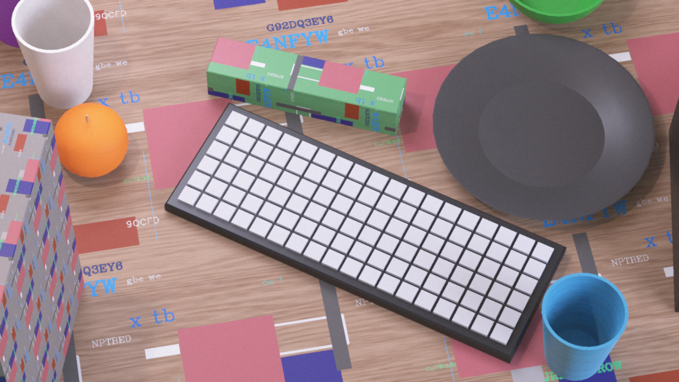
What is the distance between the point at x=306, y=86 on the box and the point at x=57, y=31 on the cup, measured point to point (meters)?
0.25
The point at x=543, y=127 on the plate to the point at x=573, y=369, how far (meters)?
0.28
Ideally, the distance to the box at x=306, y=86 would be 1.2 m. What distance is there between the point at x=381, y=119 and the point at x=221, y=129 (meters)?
0.15
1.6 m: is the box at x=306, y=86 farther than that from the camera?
yes
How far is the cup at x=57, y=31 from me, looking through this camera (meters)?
1.91
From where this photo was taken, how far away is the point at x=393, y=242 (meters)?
1.83
